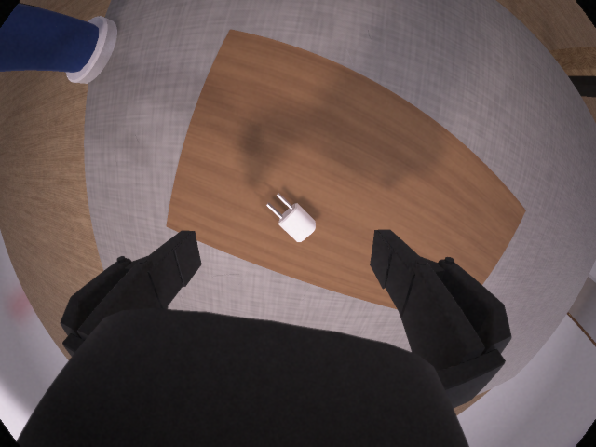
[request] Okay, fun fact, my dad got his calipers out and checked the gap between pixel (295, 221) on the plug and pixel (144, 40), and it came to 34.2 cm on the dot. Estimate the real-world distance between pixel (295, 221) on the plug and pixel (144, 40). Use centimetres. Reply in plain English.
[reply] You said it's 34.2 cm.
